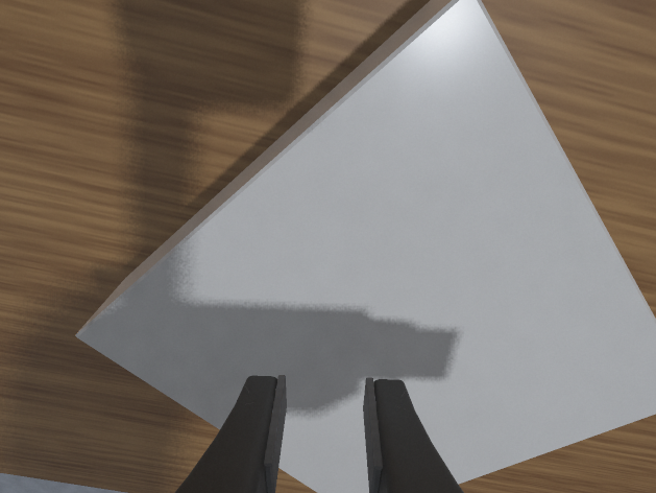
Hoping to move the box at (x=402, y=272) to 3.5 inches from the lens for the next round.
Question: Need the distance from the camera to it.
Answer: 3.7 inches

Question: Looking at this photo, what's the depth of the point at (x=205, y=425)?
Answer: 7.2 inches

